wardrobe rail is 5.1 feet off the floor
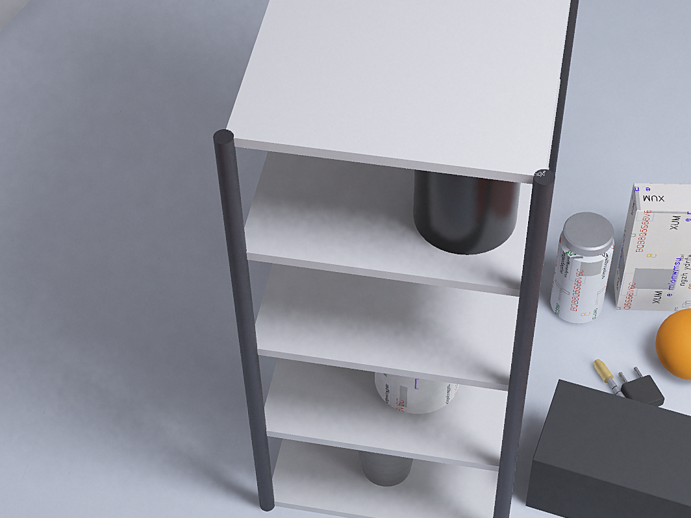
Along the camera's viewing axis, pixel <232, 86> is 6.4 feet out.
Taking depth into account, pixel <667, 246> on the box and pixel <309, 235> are 1.8 feet apart.
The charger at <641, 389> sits 5.3 feet from the camera.
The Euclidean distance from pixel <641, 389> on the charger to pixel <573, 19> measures 1.4 feet.
